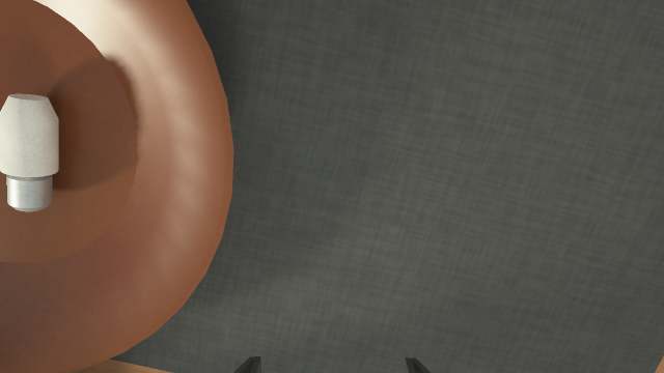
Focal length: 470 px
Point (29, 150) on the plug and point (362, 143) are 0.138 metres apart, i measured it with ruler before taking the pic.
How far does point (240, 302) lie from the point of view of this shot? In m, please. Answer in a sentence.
Measured from the camera, point (240, 302) is 0.236 metres away.
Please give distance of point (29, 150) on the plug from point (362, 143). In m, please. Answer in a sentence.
Between point (29, 150) on the plug and point (362, 143), the distance is 0.138 metres.
